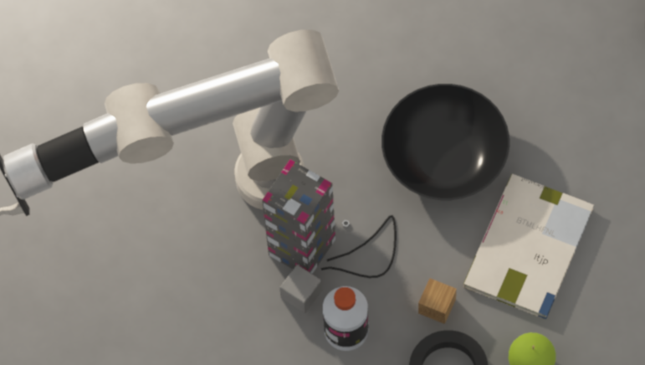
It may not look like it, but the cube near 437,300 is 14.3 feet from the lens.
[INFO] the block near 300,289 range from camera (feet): 14.3
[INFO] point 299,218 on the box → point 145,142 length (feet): 0.9
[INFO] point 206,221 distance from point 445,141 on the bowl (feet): 1.4
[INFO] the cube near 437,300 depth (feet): 14.3
